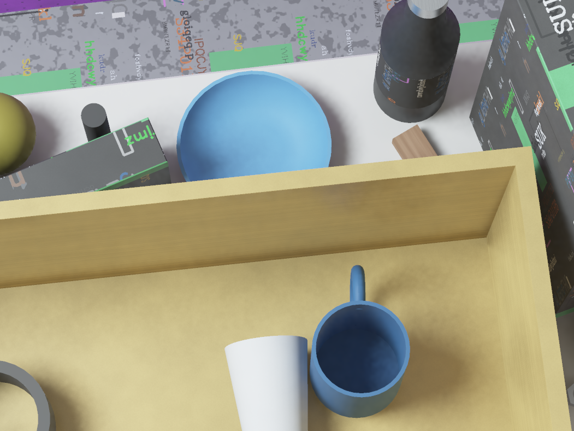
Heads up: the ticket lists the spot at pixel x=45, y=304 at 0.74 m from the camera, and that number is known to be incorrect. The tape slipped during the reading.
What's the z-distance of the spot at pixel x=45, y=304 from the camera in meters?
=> 1.75
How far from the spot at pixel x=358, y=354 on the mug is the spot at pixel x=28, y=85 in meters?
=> 0.89
